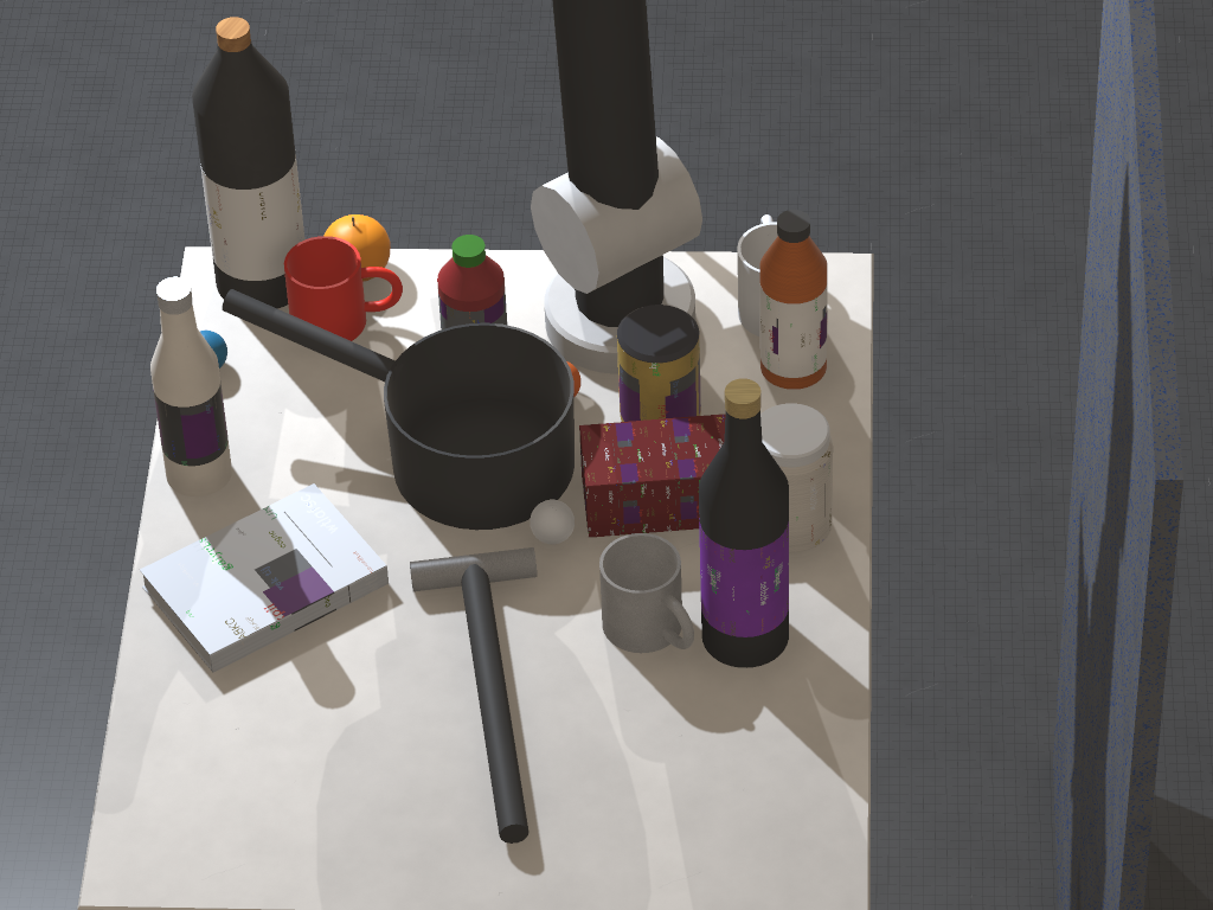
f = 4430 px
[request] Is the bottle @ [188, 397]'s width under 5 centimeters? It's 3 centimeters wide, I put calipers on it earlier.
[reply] yes
